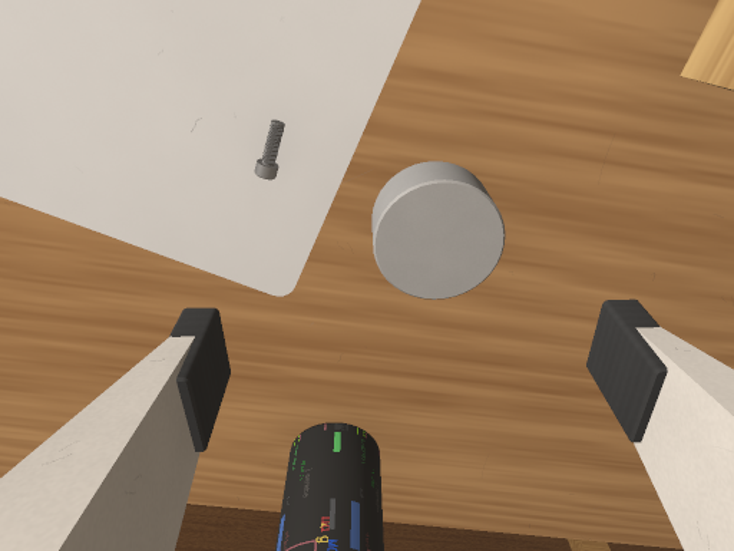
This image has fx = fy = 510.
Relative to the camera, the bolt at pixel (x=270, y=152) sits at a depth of 208 mm.
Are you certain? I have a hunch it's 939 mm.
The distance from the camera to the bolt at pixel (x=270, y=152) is 208 mm.
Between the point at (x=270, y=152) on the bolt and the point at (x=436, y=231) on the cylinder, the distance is 75 mm.
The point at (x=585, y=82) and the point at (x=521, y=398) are 168 mm apart.
